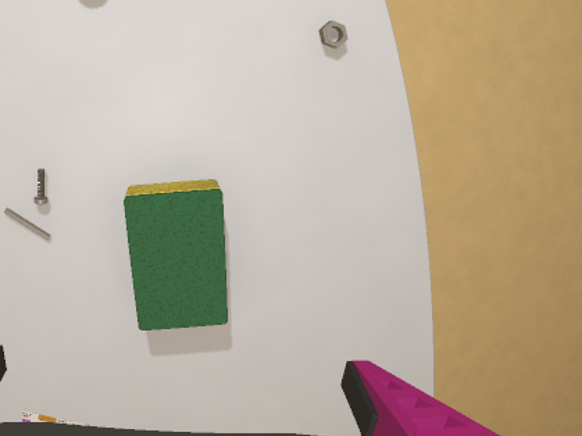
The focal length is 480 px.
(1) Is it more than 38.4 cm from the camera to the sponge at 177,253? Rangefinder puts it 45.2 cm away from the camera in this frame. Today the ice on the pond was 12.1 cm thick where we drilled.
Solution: yes
